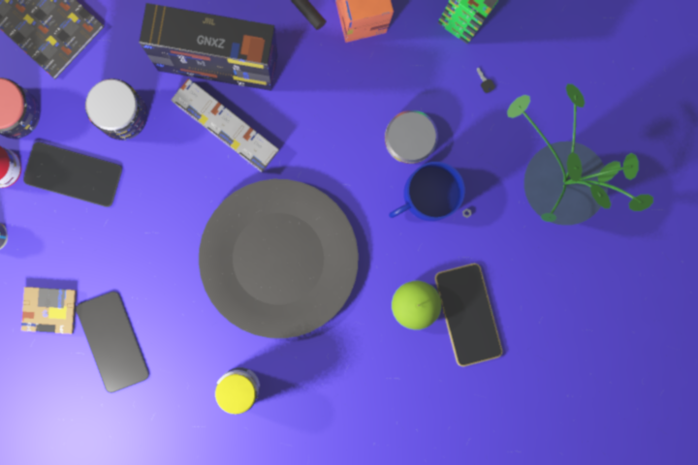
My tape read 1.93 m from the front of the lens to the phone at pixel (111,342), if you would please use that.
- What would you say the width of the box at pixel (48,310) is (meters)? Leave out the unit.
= 0.07
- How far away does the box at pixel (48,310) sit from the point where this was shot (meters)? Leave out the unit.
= 1.92
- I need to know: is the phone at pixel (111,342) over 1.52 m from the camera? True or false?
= true
